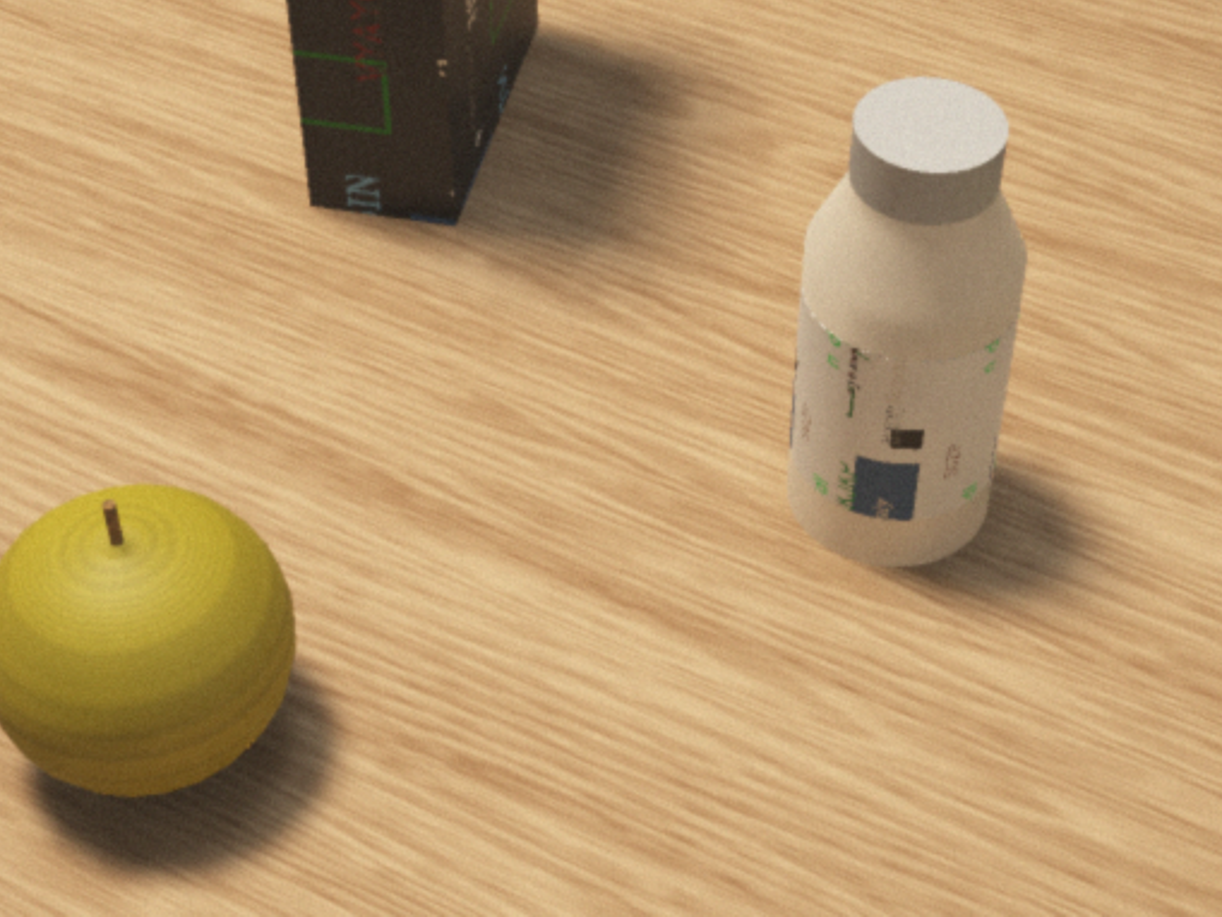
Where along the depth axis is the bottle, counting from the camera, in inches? 17.7 inches.
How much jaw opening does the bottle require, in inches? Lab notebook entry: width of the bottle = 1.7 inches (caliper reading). 1.7 inches.
